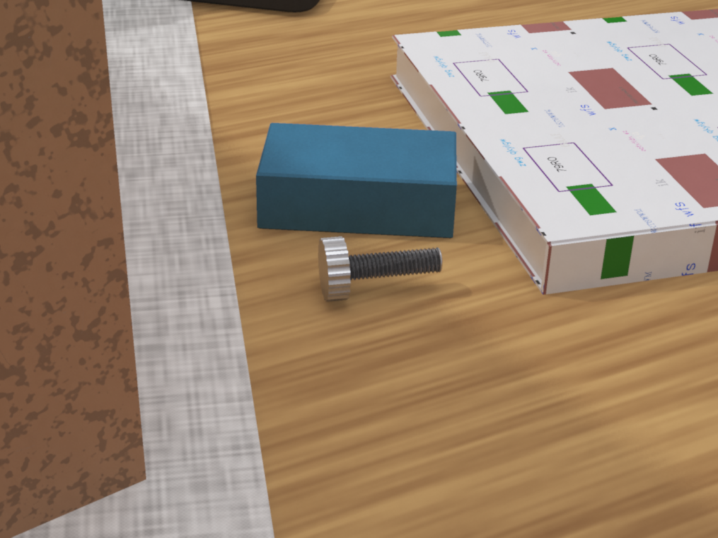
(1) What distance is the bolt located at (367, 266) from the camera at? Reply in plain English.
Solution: Maybe 14.7 in.
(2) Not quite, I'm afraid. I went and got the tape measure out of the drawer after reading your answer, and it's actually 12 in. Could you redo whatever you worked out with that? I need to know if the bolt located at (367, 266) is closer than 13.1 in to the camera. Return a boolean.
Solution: True
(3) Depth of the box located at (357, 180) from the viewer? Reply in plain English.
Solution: The camera is 12.9 in from the box located at (357, 180).
